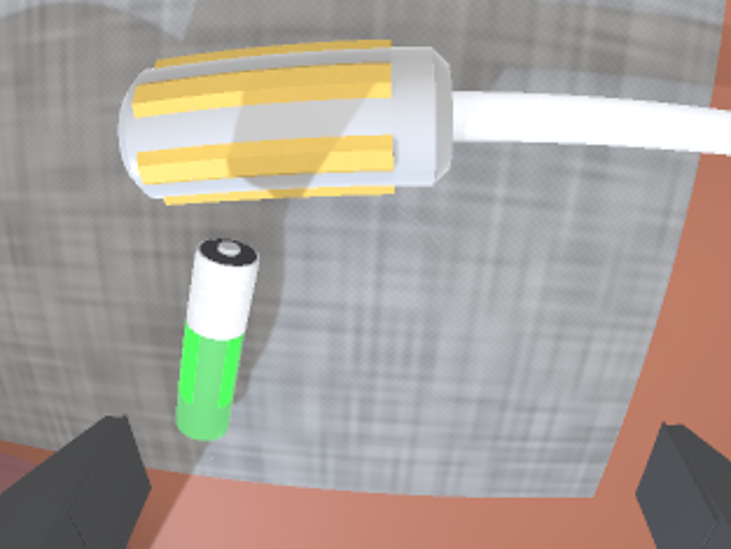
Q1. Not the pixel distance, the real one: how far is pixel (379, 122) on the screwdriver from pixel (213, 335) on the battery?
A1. Around 6.1 centimeters.

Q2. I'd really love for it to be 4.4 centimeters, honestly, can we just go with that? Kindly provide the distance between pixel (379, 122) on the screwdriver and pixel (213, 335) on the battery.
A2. Around 6.1 centimeters.

